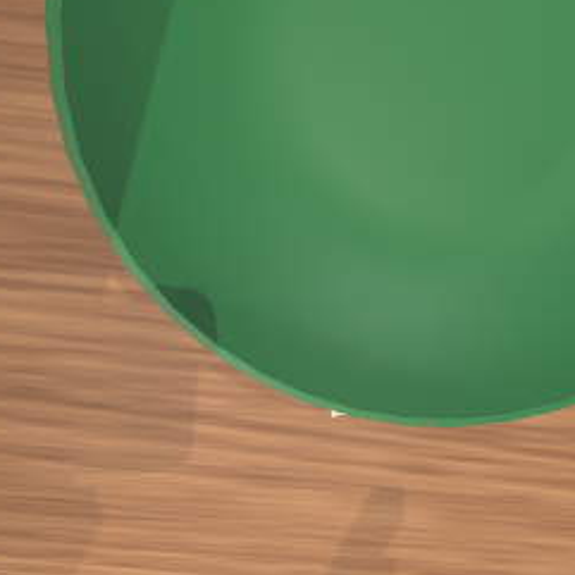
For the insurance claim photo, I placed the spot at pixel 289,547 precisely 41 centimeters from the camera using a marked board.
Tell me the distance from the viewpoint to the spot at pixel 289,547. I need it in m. 0.41 m
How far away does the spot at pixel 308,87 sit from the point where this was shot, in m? 0.262 m
